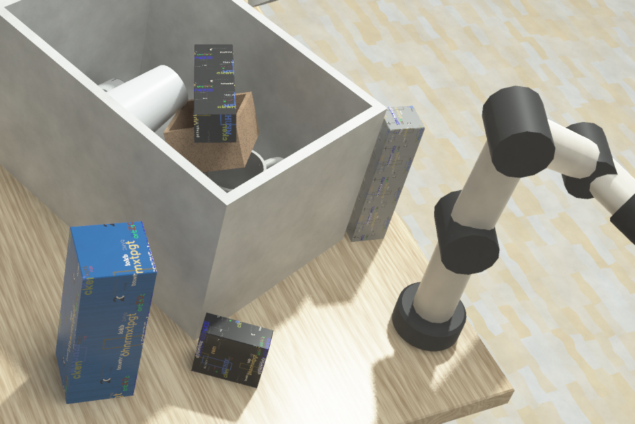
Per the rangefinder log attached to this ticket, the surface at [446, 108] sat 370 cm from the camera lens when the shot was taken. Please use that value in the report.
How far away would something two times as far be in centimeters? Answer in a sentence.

That would be 740 cm.

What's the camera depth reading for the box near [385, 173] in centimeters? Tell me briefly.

176 cm.

